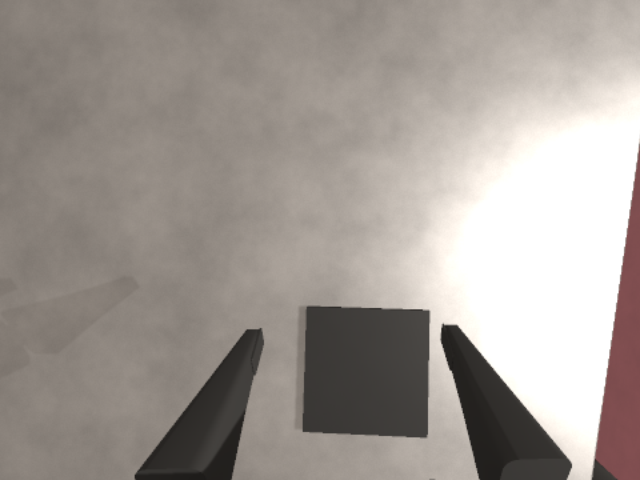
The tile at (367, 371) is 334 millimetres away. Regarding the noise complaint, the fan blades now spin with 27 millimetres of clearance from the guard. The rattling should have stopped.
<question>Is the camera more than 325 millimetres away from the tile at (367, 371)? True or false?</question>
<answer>true</answer>
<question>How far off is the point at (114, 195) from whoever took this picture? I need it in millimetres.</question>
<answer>around 381 millimetres</answer>
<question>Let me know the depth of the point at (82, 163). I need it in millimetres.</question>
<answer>around 387 millimetres</answer>
